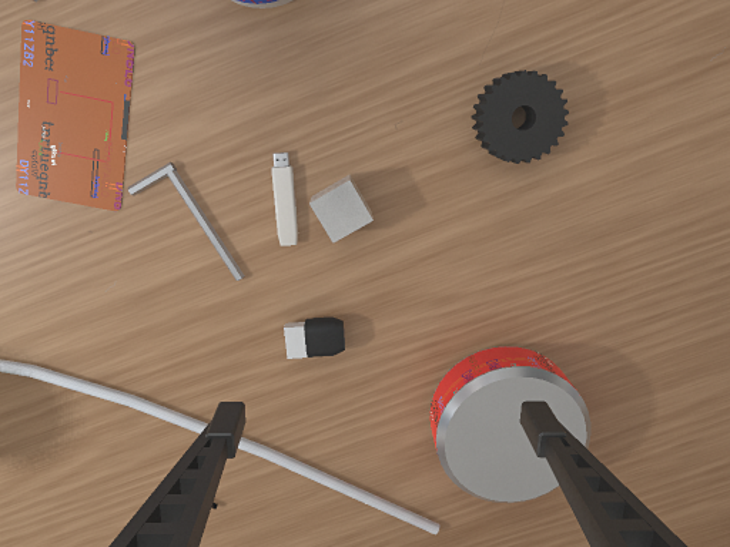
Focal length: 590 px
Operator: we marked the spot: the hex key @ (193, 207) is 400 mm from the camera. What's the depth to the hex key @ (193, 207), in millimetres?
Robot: 400 mm.
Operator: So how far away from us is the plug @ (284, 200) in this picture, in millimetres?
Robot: 398 mm.
